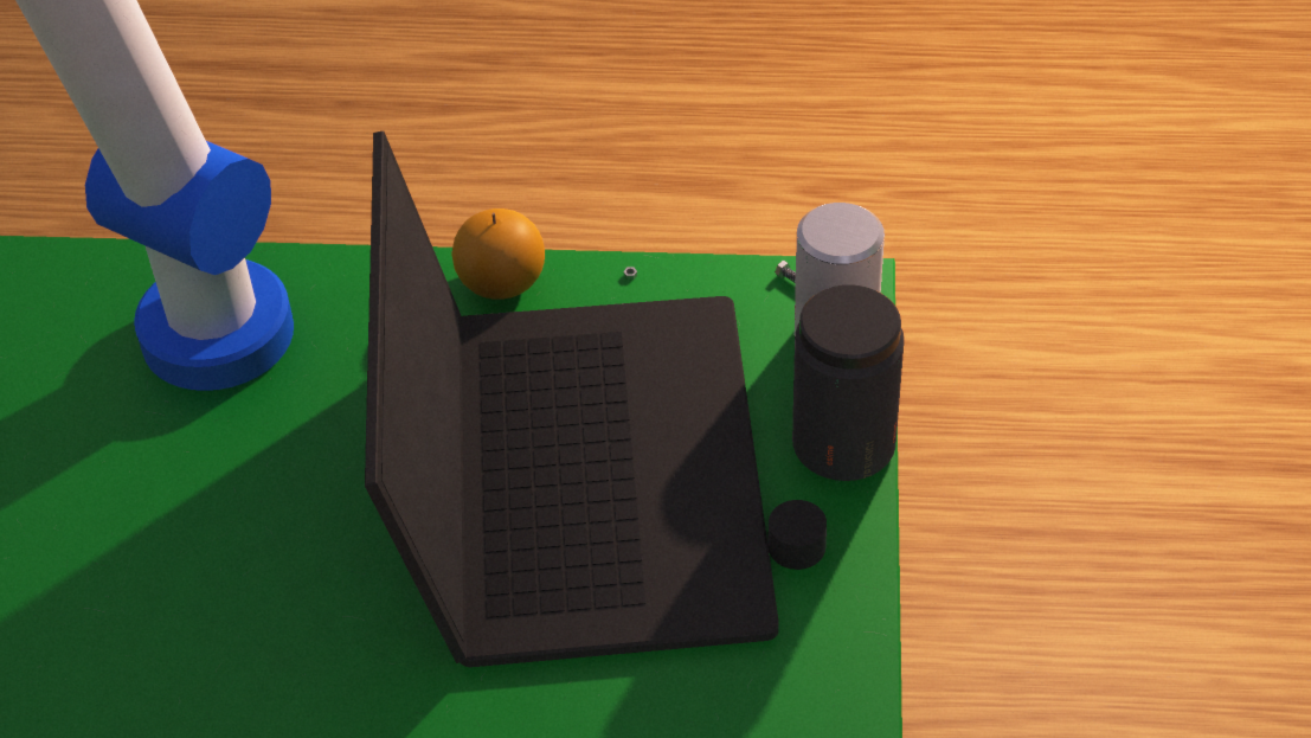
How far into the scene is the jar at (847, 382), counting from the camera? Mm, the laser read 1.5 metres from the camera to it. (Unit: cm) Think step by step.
Distance ≈ 150.0 cm (from the question)
No estimate is needed, so the answer is 150.0 cm.
